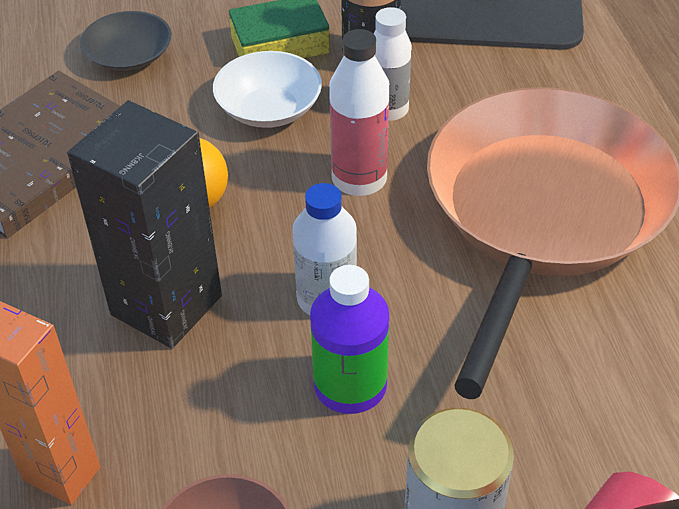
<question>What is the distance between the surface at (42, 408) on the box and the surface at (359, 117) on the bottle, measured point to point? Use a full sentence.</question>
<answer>The straight-line distance between the surface at (42, 408) on the box and the surface at (359, 117) on the bottle is 40.6 centimetres.</answer>
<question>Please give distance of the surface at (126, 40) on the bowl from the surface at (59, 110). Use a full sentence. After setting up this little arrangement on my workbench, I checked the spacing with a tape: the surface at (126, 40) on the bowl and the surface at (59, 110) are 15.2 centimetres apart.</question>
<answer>As the crow flies, the surface at (126, 40) on the bowl to the surface at (59, 110) is 15.2 centimetres.</answer>
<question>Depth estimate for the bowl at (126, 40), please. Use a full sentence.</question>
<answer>The distance from the camera to the bowl at (126, 40) is 126.7 centimetres.</answer>
